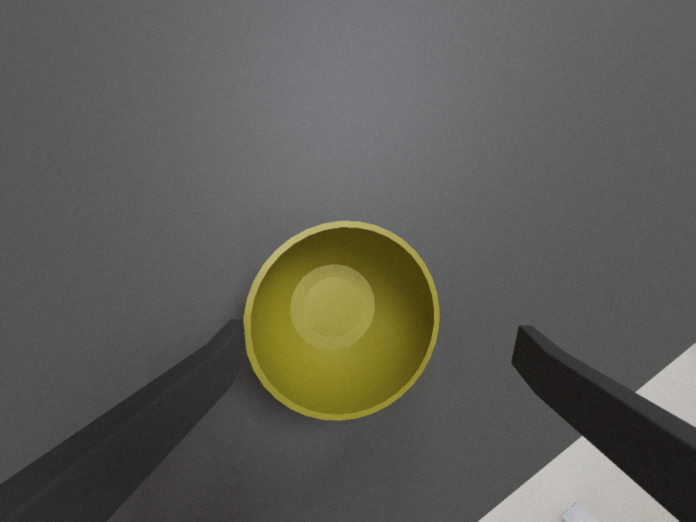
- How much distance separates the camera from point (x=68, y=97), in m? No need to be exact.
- Roughly 0.16 metres.
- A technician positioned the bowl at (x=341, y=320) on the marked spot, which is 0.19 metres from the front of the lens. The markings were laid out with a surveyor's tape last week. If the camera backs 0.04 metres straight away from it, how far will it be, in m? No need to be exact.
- Going by the figure you gave, it's 0.23 metres.
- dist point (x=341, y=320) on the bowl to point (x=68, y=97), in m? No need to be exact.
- 0.18 metres
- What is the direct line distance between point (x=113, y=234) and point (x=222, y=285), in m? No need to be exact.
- Straight line: 0.06 metres.
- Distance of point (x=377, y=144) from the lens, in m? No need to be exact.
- The camera is 0.19 metres from point (x=377, y=144).
